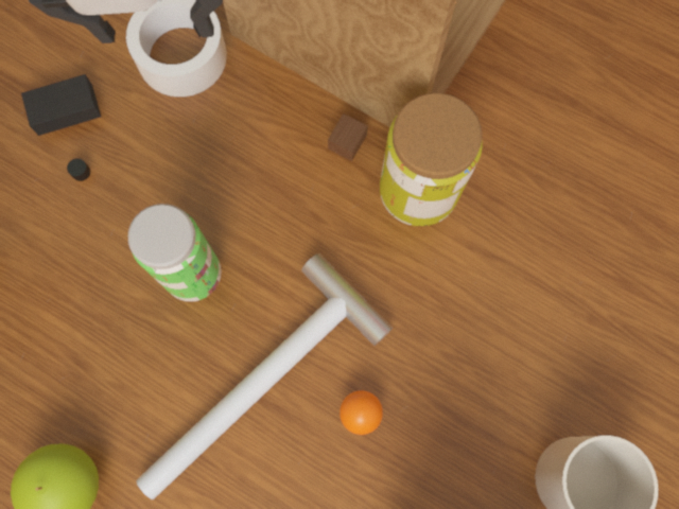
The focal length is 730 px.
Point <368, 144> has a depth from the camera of 0.83m.
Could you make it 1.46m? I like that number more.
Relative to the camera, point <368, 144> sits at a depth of 0.83m.
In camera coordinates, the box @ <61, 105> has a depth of 0.81m.
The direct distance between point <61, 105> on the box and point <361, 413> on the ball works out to 0.47m.
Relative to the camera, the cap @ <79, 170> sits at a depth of 0.8m.
